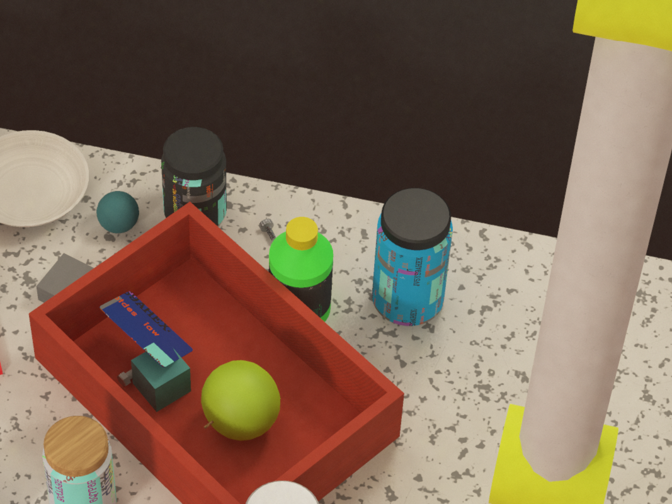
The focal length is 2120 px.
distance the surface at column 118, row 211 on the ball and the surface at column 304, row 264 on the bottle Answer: roughly 0.2 m
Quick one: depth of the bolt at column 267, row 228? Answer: roughly 2.1 m
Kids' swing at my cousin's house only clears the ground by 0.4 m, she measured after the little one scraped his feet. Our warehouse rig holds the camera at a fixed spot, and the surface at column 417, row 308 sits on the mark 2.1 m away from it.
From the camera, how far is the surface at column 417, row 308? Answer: 2.1 m
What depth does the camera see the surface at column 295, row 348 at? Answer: roughly 2.1 m
